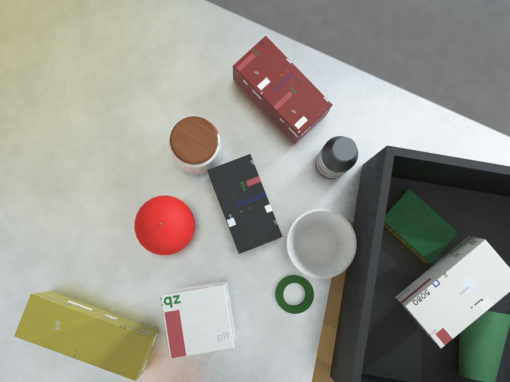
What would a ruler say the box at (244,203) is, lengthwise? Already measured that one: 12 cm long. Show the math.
Real size ≈ 12.0 cm (as stated)
No estimate is needed, so the answer is 12.0 cm.
